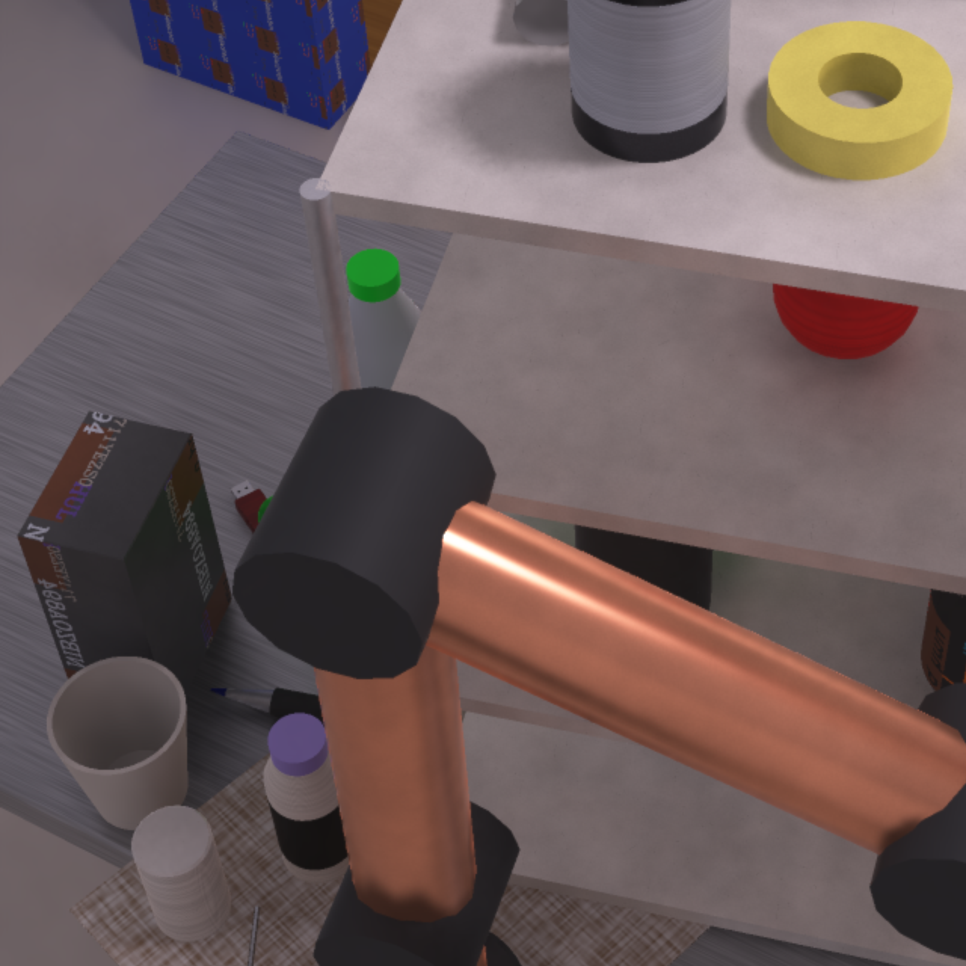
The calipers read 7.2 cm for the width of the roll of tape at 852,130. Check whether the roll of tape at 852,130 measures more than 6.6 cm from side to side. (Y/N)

Y

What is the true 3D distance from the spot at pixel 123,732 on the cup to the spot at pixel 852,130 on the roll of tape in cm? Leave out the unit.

67.5

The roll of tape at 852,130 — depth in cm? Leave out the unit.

85.5

